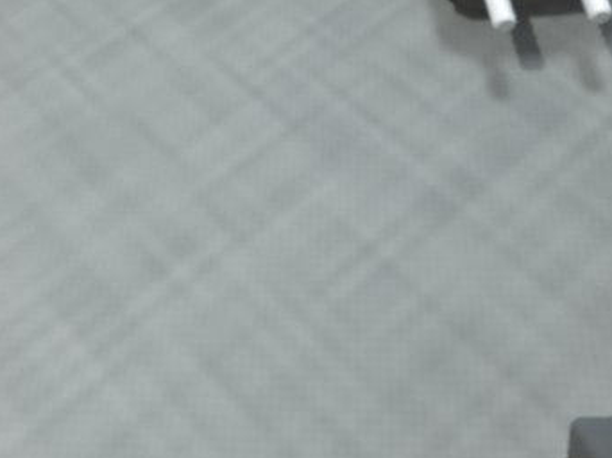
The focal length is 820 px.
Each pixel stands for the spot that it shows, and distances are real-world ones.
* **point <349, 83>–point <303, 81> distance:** 1 centimetre
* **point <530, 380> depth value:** 14 centimetres
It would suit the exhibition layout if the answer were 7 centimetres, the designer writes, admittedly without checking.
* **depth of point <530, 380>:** 14 centimetres
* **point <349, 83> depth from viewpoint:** 17 centimetres
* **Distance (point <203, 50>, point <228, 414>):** 8 centimetres
